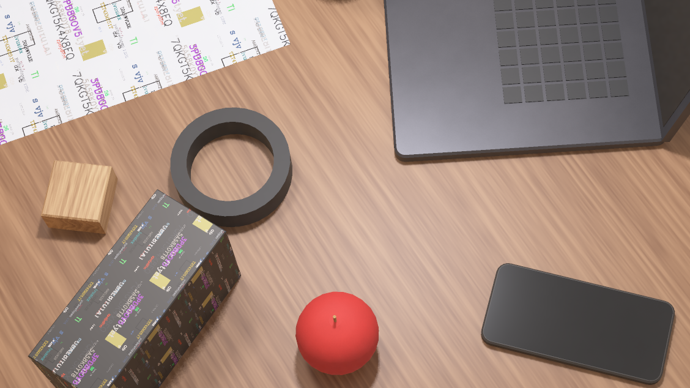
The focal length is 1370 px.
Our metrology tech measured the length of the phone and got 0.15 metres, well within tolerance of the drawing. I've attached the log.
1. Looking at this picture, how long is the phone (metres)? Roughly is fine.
0.15 metres
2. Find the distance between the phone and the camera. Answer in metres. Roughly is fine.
1.12 metres
